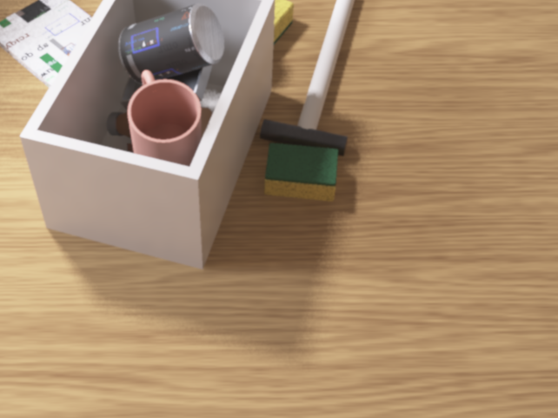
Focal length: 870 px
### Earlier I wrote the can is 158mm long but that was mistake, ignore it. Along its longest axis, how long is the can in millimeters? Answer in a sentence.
The longest visible dimension of the can is 125mm.

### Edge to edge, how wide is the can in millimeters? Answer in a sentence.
Edge to edge, the can spans 70mm.

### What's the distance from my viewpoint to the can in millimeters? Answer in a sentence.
The depth of the can is 1010mm.

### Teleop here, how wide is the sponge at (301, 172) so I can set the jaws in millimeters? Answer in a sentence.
Edge to edge, the sponge at (301, 172) spans 84mm.

